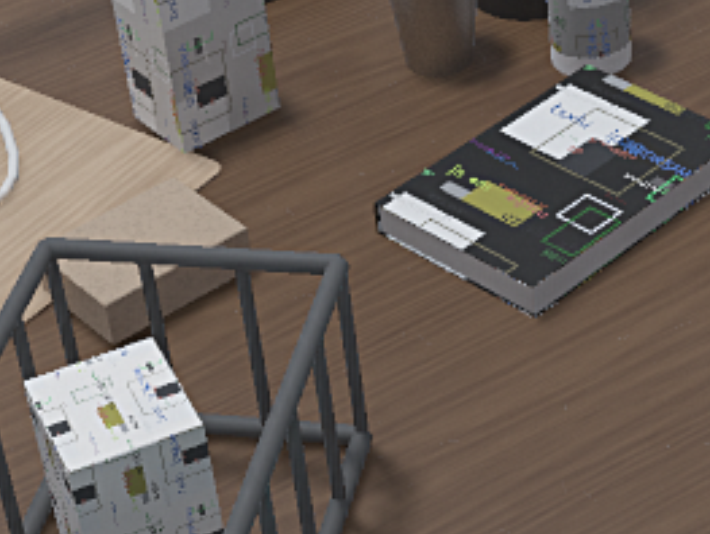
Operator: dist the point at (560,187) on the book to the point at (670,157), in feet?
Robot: 0.2
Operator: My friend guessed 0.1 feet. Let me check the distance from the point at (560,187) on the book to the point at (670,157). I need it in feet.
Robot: 0.2
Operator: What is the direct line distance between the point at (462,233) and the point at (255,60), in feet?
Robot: 0.7
